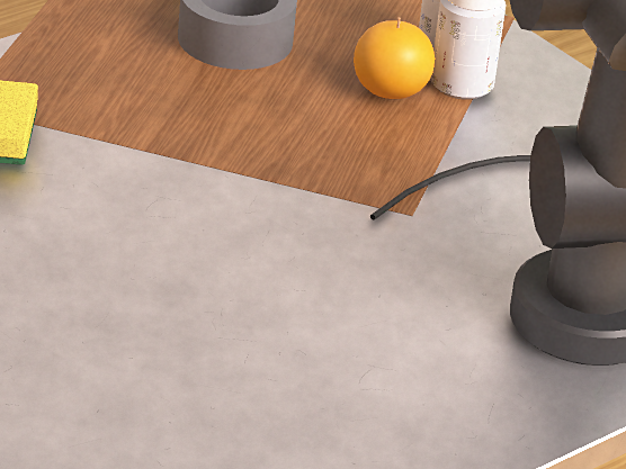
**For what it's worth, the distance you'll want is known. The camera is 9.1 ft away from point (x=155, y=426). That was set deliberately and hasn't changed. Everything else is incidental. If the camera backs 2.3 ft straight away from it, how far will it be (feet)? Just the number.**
11.4

